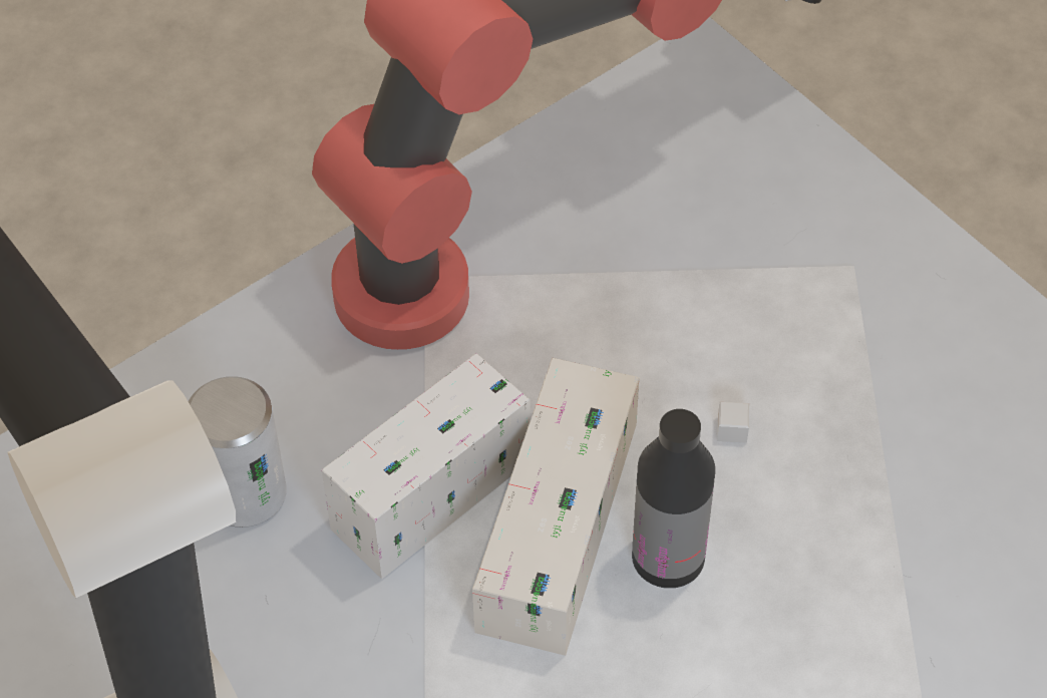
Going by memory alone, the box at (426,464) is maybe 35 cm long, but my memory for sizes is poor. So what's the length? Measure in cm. 18
